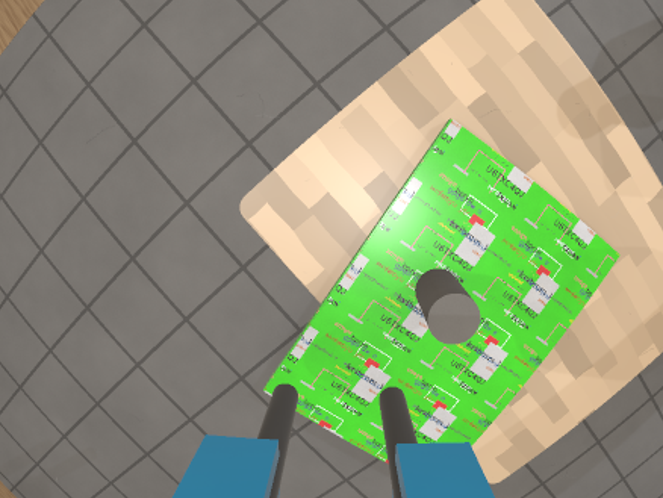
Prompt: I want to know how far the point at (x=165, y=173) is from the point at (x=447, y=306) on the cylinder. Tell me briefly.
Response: Somewhere around 19.9 cm.

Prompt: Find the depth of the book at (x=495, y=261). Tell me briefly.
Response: 29.9 cm or so.

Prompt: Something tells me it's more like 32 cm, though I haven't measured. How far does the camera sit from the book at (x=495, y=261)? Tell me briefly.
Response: 29.9 cm from the camera.

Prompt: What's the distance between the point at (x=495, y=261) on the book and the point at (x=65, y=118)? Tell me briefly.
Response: ~31.2 cm

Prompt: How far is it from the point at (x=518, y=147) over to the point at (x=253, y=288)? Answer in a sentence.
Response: They're about 19.7 cm apart.

